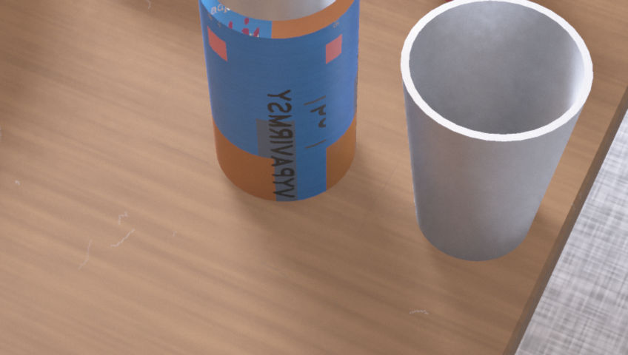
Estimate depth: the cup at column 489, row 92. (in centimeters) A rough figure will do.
56 centimeters.
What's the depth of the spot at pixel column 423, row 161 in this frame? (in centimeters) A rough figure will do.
52 centimeters.
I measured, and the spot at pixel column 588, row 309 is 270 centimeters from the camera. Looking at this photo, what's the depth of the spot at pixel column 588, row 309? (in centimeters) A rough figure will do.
270 centimeters.
